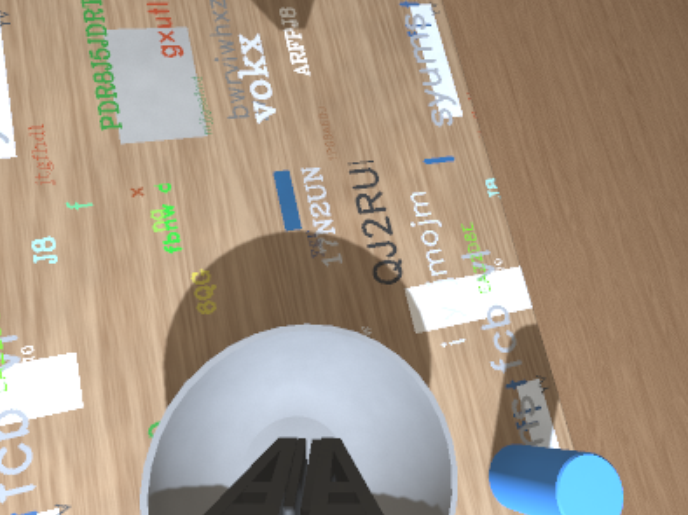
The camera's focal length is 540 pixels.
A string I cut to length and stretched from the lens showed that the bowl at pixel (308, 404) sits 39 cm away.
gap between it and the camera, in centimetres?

Based on your figure, 39 cm.

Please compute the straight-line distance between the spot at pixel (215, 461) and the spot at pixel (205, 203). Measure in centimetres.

Straight line: 18.9 cm.

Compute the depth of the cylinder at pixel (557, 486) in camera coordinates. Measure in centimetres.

32.6 cm from the camera.

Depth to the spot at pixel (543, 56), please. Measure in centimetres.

Depth: 184.3 cm.

